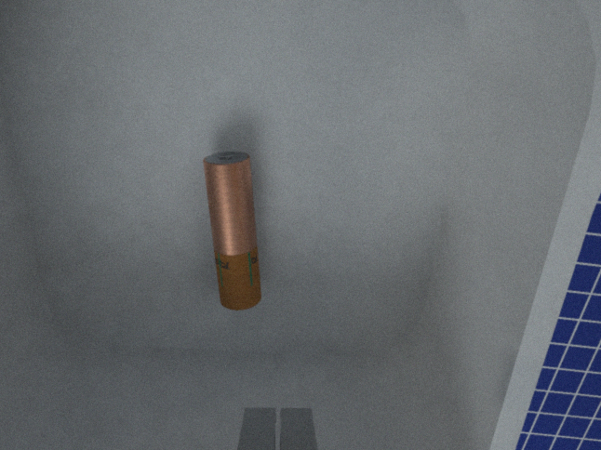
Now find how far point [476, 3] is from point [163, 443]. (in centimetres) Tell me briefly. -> Around 19.1 cm.
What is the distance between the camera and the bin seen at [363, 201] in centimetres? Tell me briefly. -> Roughly 20.4 cm.
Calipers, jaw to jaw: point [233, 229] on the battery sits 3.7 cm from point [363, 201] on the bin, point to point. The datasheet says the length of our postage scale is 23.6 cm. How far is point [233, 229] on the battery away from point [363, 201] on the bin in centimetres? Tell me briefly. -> 3.7 cm
